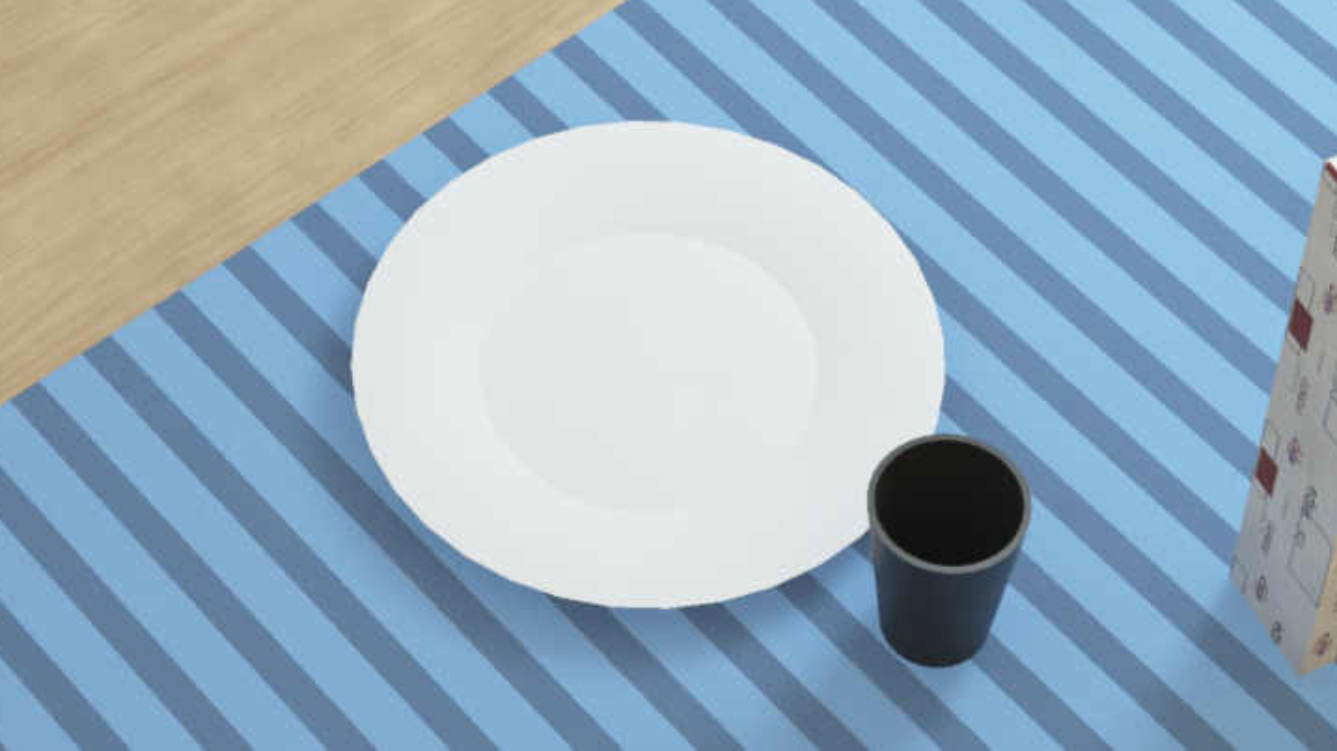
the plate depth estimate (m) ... 1.72
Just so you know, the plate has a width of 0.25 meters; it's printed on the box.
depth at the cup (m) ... 1.6
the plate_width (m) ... 0.25
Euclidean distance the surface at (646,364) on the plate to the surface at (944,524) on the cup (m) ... 0.16
